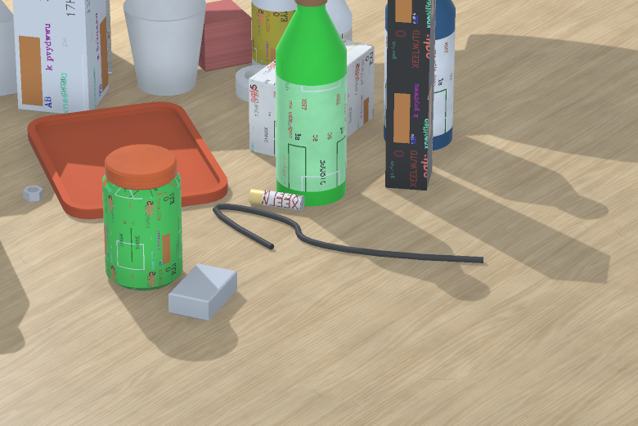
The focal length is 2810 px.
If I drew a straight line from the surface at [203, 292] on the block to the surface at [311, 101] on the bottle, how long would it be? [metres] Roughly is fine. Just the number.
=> 0.2
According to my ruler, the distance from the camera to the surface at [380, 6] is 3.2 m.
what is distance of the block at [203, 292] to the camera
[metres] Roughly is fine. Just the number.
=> 2.6
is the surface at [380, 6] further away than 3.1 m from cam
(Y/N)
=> Y
